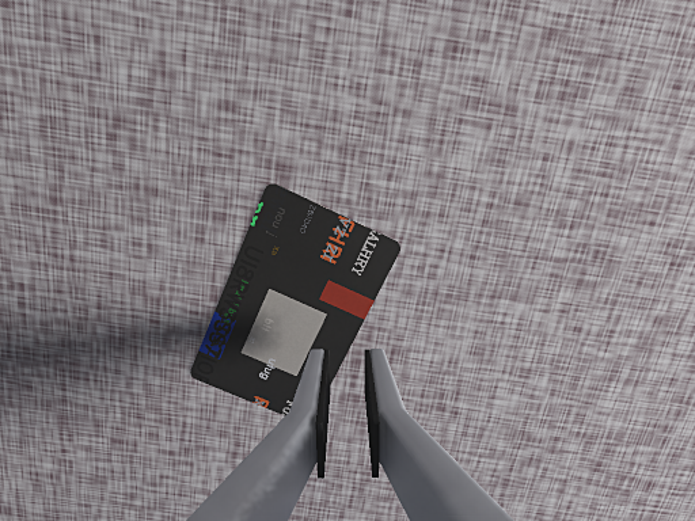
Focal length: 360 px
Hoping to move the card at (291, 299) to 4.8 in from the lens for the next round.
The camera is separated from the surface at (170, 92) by 4.7 in.
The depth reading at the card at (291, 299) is 5.4 in.
